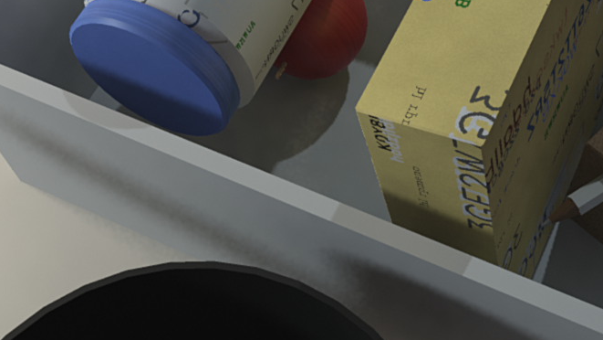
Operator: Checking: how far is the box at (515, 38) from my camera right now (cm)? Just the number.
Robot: 36
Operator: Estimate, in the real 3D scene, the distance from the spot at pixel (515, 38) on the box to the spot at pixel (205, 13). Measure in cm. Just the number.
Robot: 13
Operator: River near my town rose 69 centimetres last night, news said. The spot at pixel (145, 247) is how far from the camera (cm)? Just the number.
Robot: 53
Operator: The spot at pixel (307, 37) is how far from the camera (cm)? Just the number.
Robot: 51
